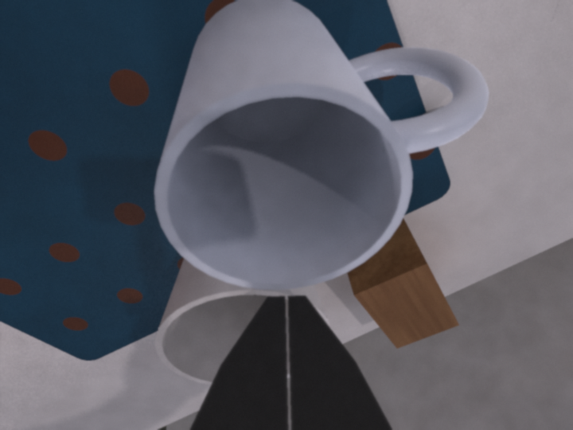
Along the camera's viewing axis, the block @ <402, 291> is 22.1 centimetres out.
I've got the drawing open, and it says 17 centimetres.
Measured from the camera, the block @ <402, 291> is 17 centimetres away.
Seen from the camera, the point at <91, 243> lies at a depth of 17.5 centimetres.
